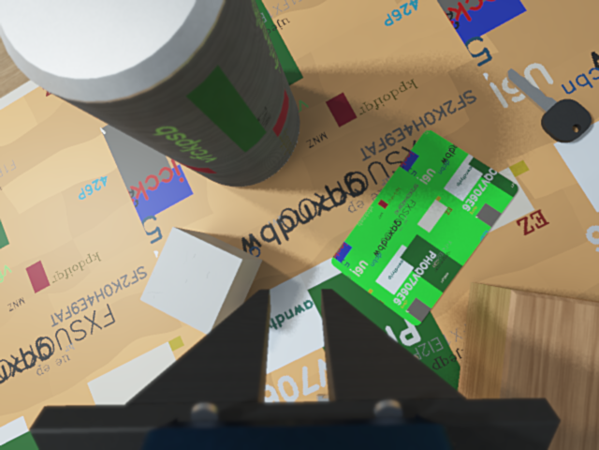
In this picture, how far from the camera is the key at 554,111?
18.9 centimetres
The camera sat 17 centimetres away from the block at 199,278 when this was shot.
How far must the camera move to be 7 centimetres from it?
10 centimetres
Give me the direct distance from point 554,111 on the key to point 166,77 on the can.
18 centimetres
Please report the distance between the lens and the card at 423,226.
19.1 centimetres
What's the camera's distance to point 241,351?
9 centimetres
